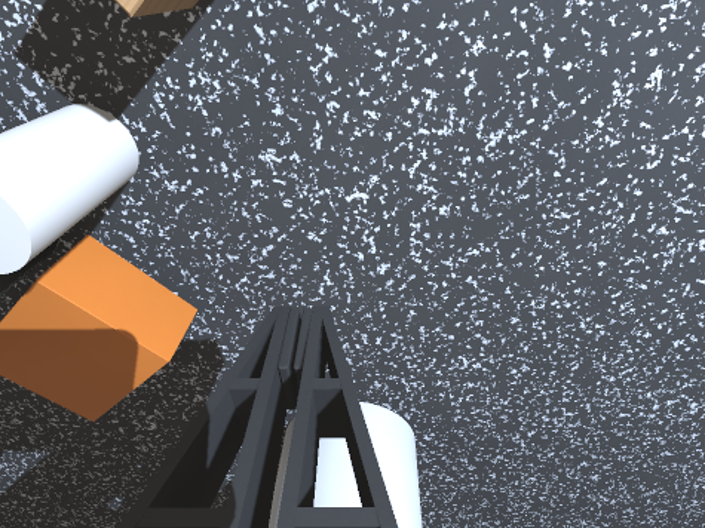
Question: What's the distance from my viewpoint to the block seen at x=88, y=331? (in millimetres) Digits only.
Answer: 167

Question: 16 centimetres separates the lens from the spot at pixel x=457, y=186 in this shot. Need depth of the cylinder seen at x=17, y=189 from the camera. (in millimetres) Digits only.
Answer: 109

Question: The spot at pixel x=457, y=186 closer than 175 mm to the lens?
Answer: Yes.

